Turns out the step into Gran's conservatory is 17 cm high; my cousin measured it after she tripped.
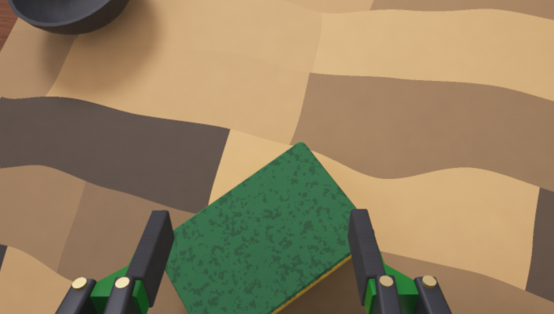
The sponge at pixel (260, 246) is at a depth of 20 cm.
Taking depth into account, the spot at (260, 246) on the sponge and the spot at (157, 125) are 12 cm apart.
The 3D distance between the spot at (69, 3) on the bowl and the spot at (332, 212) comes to 28 cm.
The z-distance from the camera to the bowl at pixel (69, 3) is 32 cm.
